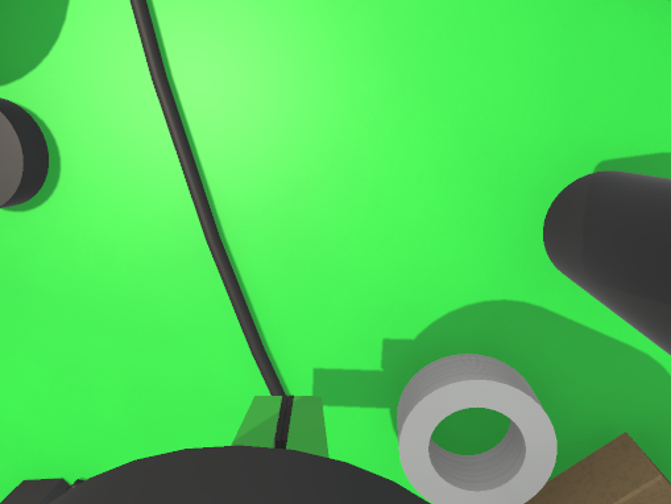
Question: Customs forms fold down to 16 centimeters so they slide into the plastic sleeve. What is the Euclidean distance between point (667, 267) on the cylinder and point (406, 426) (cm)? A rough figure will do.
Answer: approx 10 centimeters

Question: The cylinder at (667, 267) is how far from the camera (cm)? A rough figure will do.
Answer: I'd estimate 9 centimeters.

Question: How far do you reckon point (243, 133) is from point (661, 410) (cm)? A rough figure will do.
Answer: ~18 centimeters

